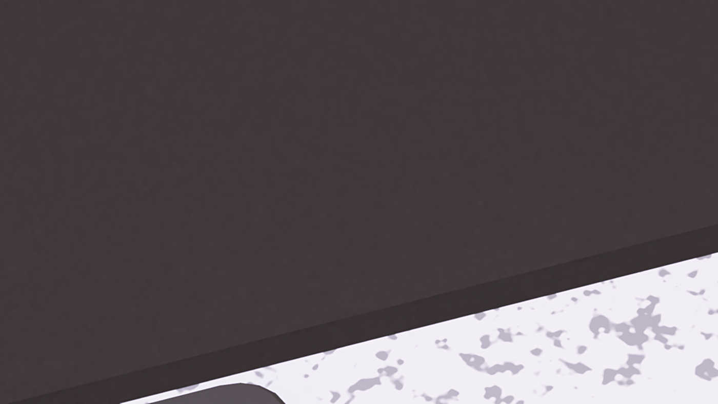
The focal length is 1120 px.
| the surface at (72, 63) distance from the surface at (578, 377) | 24.6 cm |
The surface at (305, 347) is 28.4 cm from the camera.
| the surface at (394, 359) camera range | 42.3 cm |
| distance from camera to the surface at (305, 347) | 28.4 cm |
